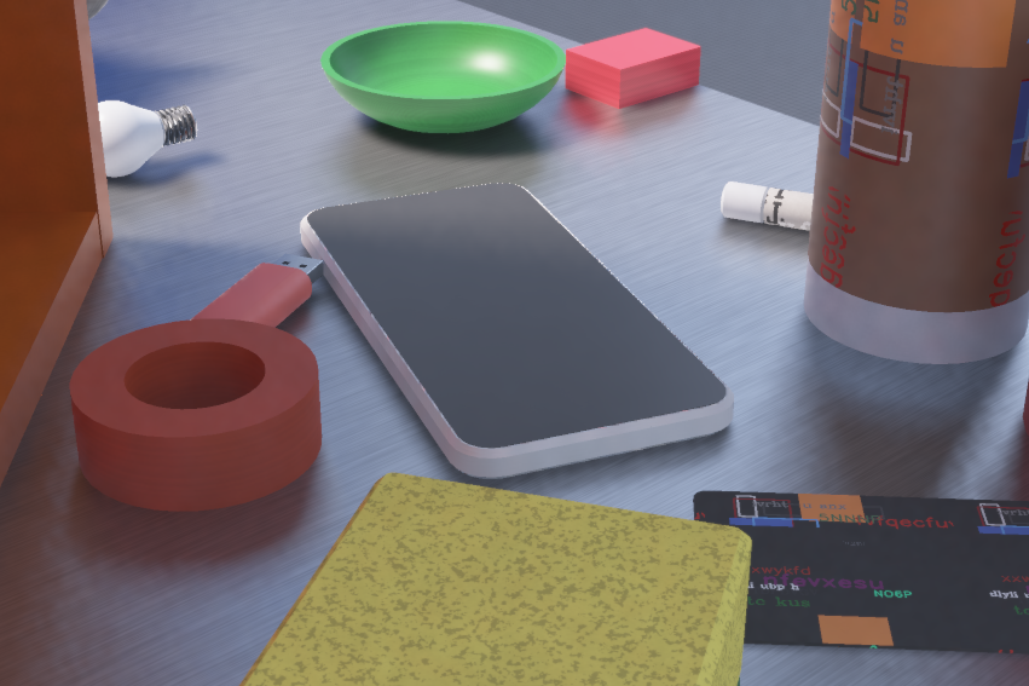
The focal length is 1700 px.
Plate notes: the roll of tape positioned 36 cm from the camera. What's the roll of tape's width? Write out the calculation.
Depth = 36.0 cm, as given
Edges: (74, 423), (319, 406)
Size in the image = sqrt((319 - 74)^2 + (423 - 406)^2) = 246 px
True size = depth * size in the image / focal length = 36.0 * 246 / 1700 = 5.2 cm
